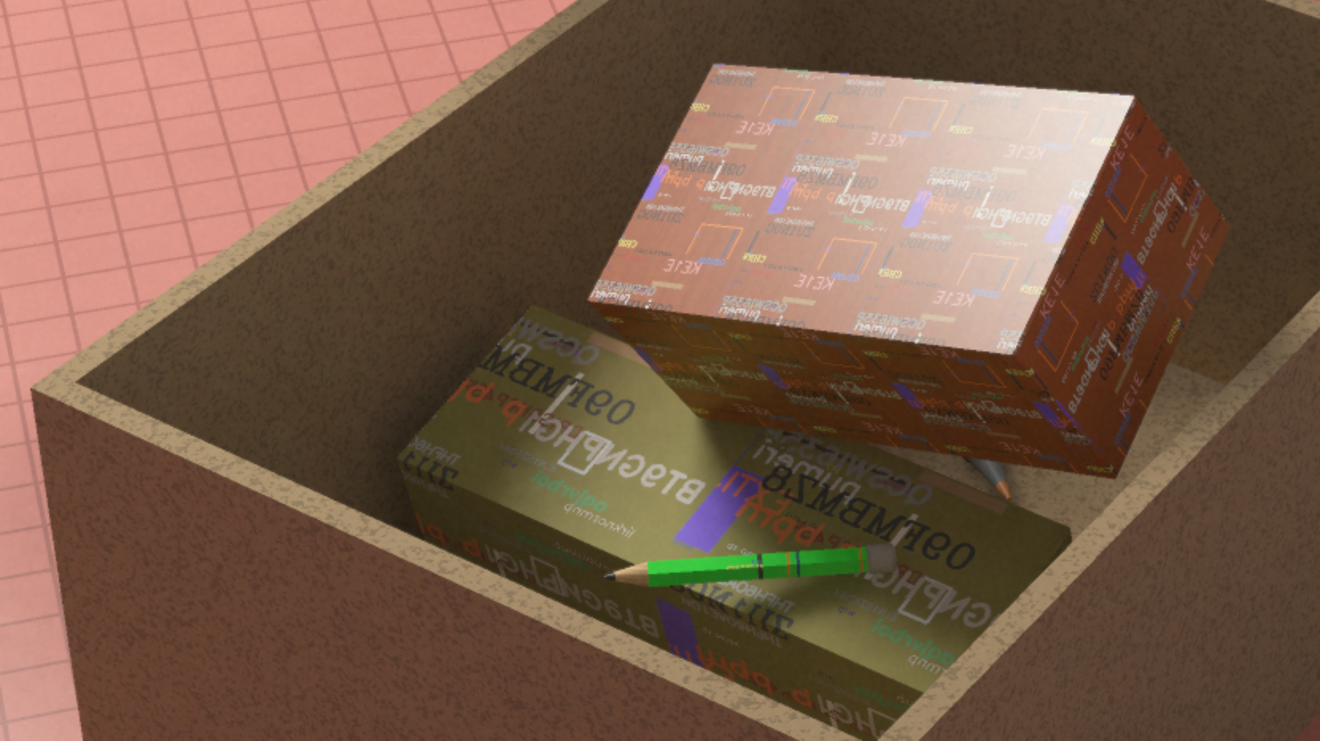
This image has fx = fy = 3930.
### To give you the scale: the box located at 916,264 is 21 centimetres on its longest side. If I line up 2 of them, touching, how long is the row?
Going by the figure you gave, it's 42 centimetres.

